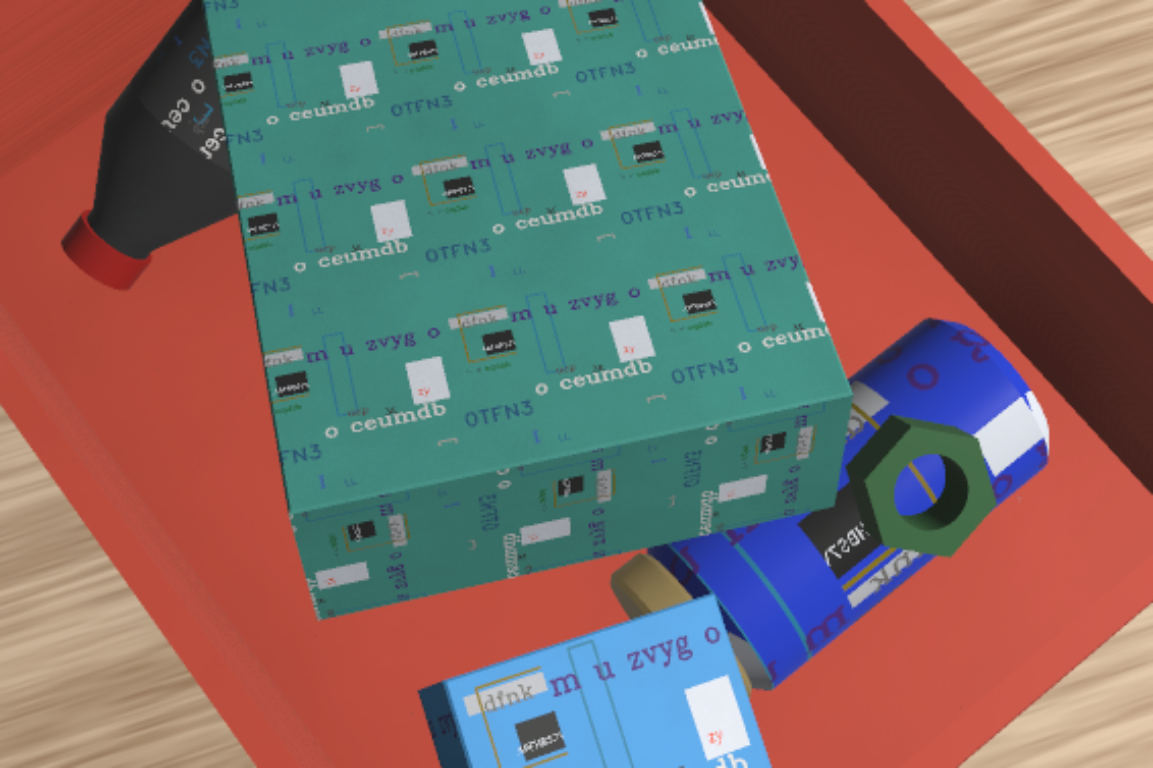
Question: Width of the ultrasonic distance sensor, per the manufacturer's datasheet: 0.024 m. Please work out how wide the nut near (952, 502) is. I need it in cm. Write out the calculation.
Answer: Distance ~ 60.4 cm
Edges: (870, 440), (973, 530)
Apparent size = sqrt((973 - 870)**2 + (530 - 440)**2) = 137 px
Focal length ~ 1940 px
Actual size = distance * apparent size / focal length = 60.4 * 137 / 1940 = 4.3 cm
